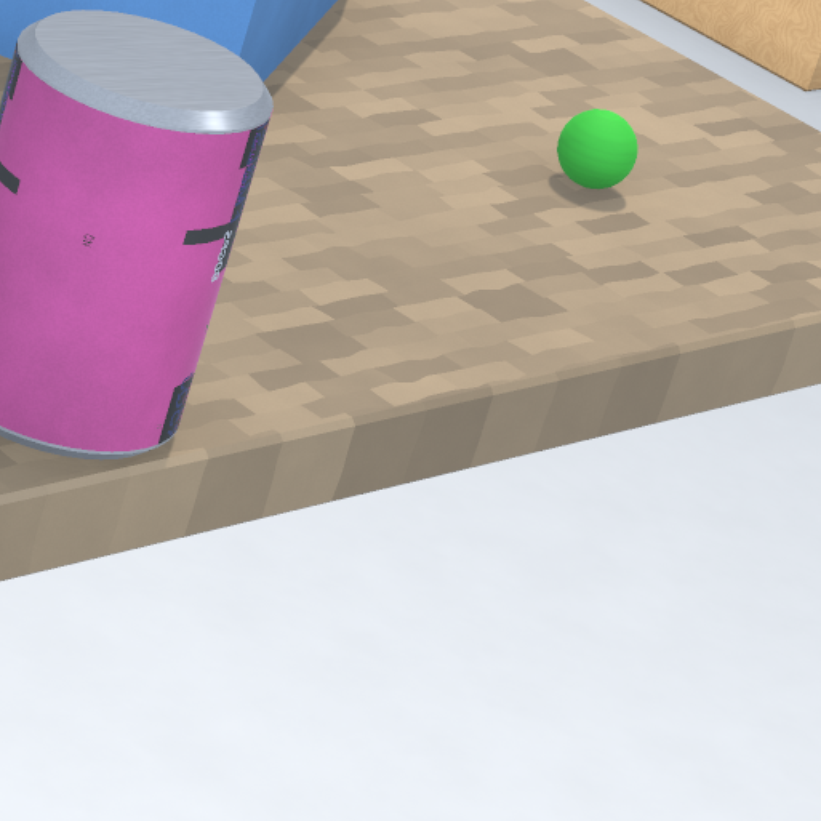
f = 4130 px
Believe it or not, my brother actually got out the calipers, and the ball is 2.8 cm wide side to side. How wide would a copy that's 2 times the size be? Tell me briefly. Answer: Going by the figure you gave, it's 5.6 cm.
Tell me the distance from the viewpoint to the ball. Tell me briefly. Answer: The distance from the camera to the ball is 147.1 cm.
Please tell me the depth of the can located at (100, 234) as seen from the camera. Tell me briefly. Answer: The distance between the lens and the can located at (100, 234) is 115.3 cm.
